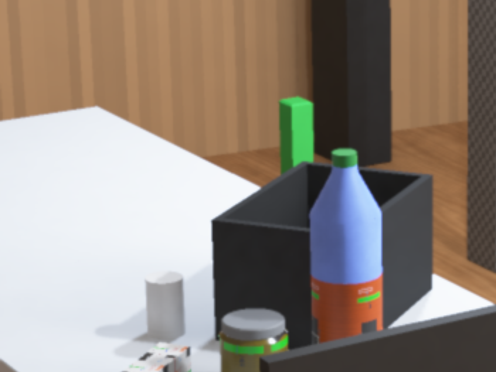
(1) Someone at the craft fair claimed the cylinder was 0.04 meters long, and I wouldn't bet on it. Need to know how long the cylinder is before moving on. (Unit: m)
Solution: Along its longest axis, the cylinder measures 0.09 meters.
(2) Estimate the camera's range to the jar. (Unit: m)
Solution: The z-distance from the camera to the jar is 2.77 meters.
